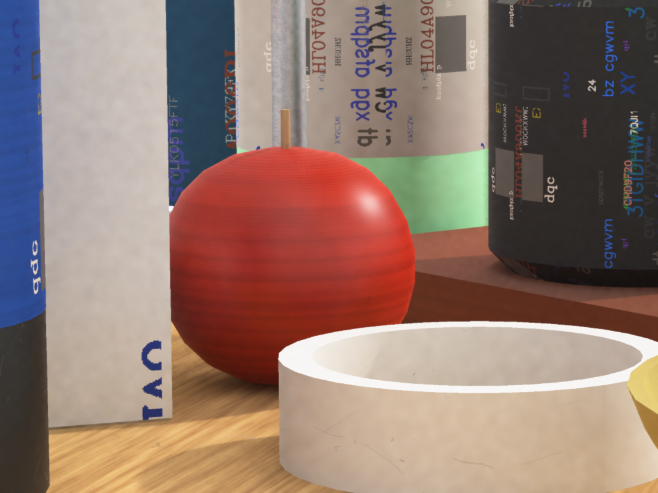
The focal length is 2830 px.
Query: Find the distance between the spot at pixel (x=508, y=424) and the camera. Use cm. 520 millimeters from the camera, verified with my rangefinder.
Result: 52
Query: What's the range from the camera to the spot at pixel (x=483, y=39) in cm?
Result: 79.9
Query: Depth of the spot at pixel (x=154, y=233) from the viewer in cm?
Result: 59.2
